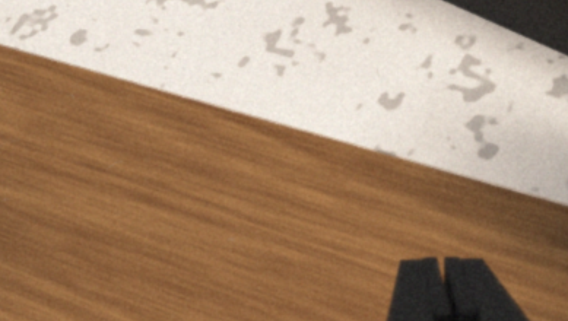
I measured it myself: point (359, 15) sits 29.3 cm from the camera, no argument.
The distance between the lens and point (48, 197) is 28.7 cm.
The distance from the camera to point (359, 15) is 29.3 cm.
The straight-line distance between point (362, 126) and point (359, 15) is 4.1 cm.
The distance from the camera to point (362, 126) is 27.1 cm.
